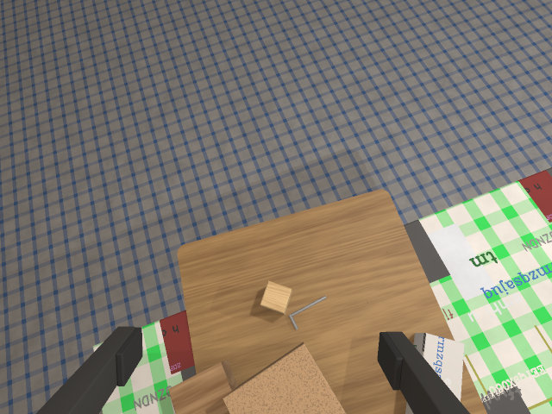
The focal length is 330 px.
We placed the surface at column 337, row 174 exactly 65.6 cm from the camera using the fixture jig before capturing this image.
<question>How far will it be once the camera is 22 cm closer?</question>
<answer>43.6 cm</answer>
